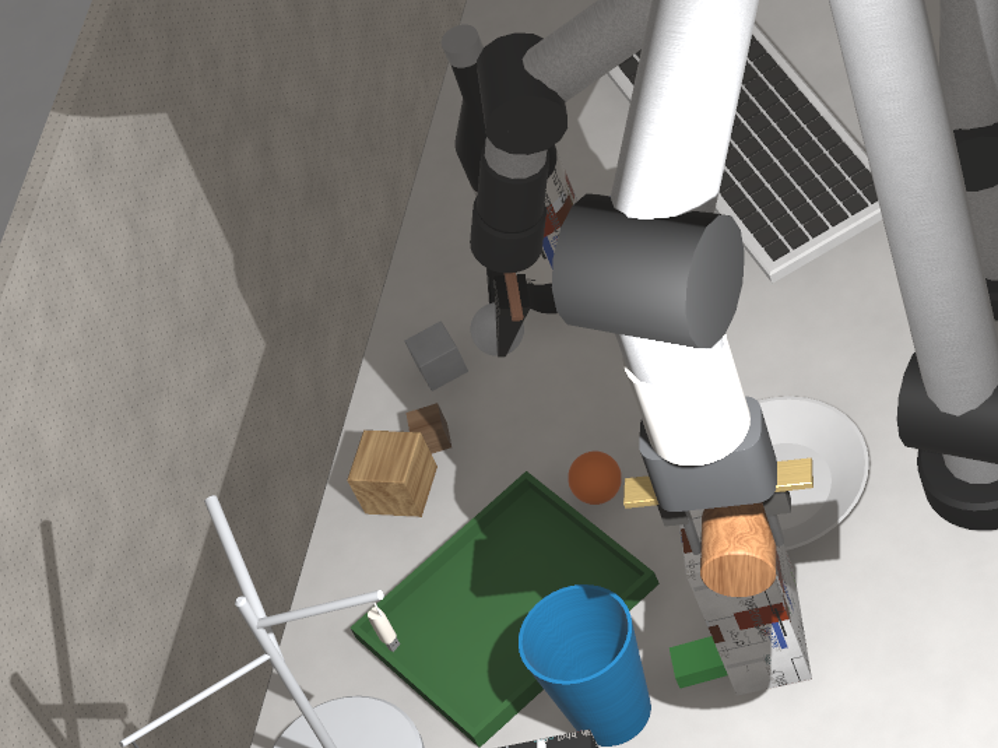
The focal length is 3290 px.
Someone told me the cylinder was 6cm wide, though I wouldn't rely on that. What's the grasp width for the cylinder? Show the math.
Distance from the camera ~ 209.4 cm
Edge pixels: (700, 549), (775, 549)
Apparent size = 775 - 700 = 75 px
Physical size = distance from the camera * apparent size / focal length = 209.4 * 75 / 3290 = 4.8 cm
